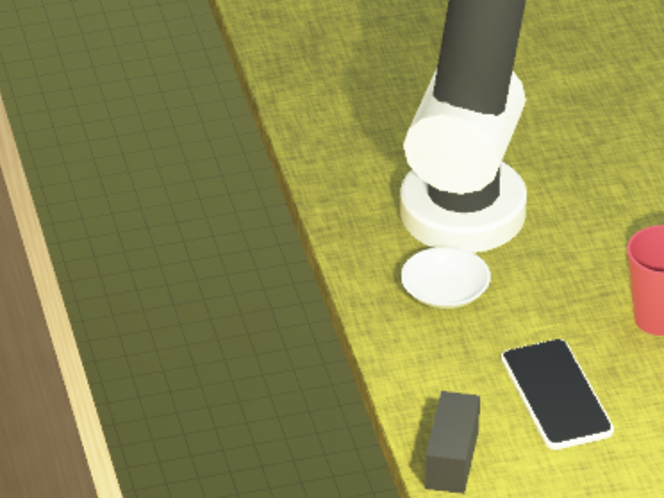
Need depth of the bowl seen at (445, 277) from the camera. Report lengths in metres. 3.62 m
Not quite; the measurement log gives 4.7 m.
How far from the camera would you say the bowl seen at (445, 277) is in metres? 4.7 m
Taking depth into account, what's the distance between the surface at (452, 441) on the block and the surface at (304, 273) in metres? 2.15 m
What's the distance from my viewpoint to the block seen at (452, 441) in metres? 4.38 m
